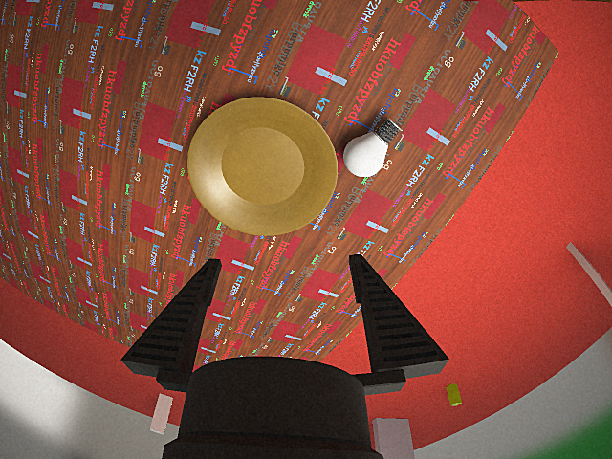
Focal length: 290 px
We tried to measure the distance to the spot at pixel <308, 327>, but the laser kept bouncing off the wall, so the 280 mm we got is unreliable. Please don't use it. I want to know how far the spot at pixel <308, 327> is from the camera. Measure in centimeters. The depth is 58.9 cm.
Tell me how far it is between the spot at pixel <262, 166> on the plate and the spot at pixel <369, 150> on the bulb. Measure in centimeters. Just about 14.3 cm.
